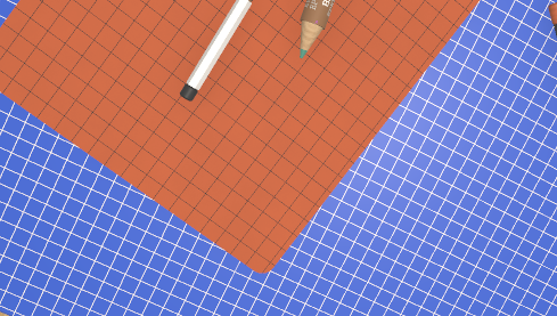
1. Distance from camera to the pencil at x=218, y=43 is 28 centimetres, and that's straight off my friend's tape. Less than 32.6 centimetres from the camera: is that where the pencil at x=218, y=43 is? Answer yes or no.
yes
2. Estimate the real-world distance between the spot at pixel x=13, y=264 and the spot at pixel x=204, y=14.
approximately 15.7 centimetres
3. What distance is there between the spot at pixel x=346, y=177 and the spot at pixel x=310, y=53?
approximately 6.6 centimetres
